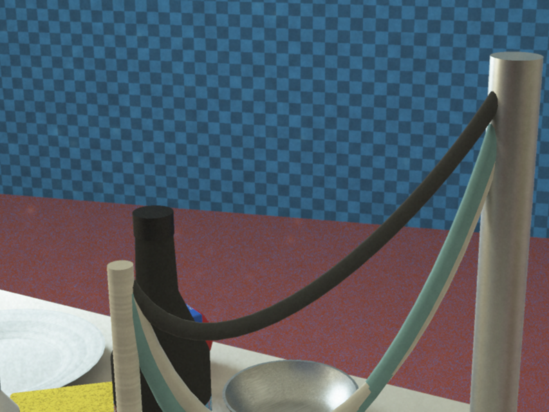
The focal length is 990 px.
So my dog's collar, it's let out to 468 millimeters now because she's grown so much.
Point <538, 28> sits 3744 millimeters from the camera.
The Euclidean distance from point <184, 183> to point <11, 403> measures 3491 millimeters.
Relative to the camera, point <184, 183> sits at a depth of 4354 millimeters.
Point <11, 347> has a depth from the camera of 1180 millimeters.
